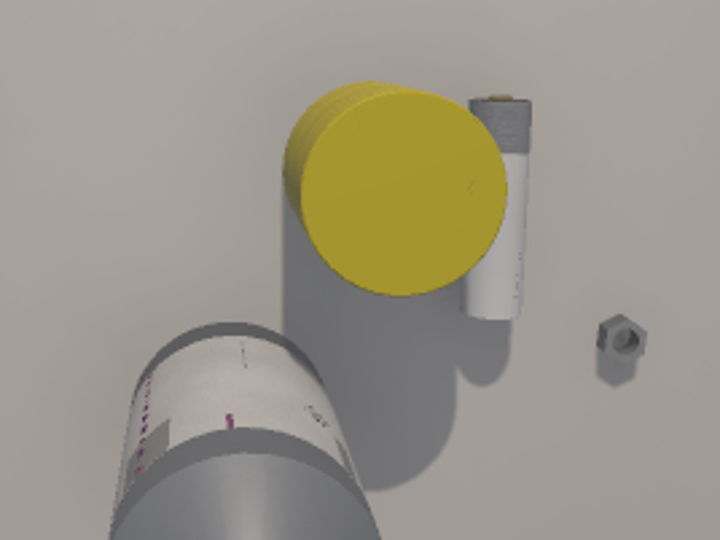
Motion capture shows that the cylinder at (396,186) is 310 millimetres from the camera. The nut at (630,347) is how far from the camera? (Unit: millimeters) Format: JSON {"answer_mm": 400}
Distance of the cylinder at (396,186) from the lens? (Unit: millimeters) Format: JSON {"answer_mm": 310}
